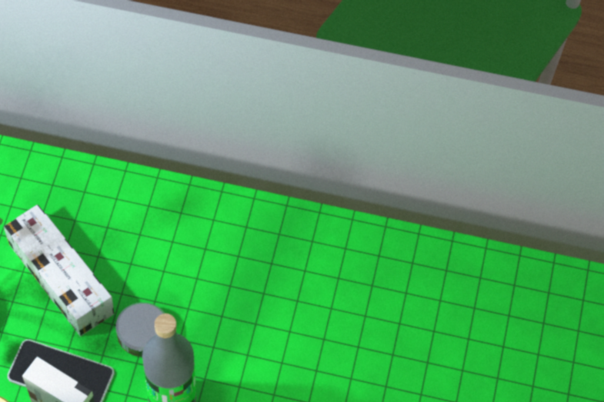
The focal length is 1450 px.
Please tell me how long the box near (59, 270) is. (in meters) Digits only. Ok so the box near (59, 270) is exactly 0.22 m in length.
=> 0.22
